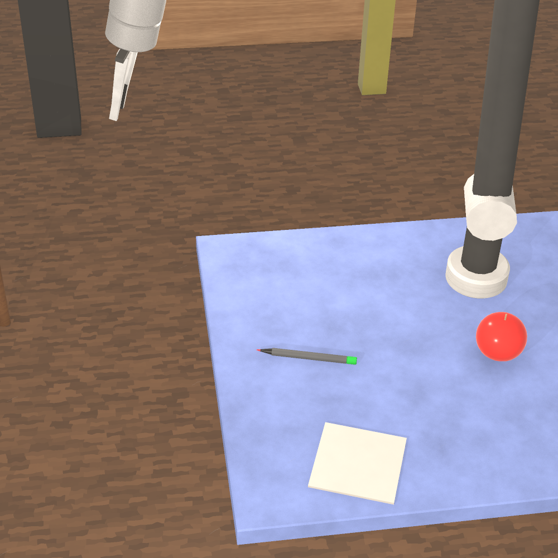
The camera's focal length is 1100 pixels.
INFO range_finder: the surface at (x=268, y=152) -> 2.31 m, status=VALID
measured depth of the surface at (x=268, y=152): 2.31 m
